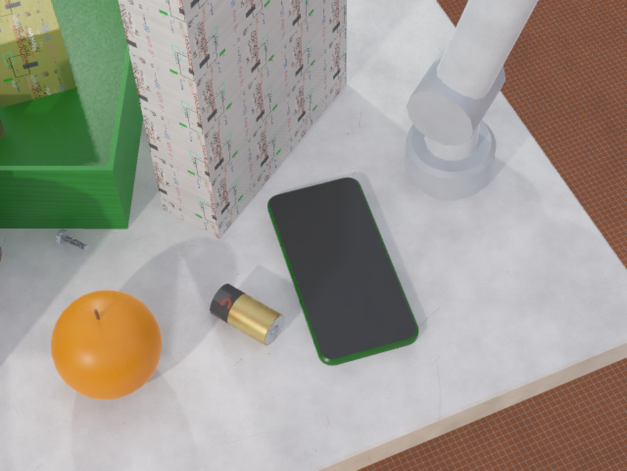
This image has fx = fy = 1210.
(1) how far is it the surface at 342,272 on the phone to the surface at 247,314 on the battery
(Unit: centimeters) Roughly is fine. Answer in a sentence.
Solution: I get 9 cm.
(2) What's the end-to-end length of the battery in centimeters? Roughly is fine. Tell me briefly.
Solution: around 6 cm
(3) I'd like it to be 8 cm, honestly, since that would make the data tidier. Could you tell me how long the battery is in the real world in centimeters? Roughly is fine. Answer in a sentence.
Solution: It's 6 cm long.
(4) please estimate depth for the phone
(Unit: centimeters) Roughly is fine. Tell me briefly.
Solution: Roughly 92 cm.
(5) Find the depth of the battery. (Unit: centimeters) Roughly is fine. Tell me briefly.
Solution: Looks like 88 cm.
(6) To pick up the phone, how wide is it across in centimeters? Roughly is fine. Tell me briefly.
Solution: About 8 cm.
